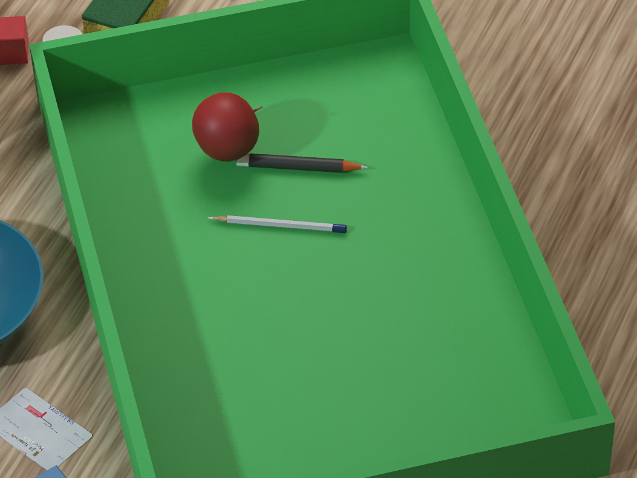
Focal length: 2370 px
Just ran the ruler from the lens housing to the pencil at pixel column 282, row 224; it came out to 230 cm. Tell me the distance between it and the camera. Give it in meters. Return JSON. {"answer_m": 2.3}
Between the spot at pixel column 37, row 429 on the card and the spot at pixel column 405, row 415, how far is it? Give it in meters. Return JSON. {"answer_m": 0.33}
